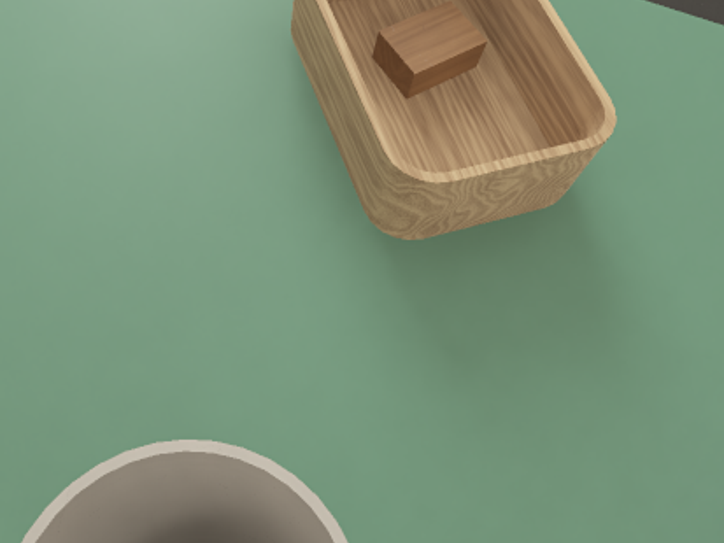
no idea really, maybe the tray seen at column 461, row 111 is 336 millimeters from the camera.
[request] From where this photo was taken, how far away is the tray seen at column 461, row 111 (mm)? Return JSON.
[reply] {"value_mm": 370}
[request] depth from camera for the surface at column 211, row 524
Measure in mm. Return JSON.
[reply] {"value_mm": 230}
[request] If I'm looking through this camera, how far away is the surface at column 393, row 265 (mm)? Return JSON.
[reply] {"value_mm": 326}
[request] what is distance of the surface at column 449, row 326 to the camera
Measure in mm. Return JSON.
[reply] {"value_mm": 316}
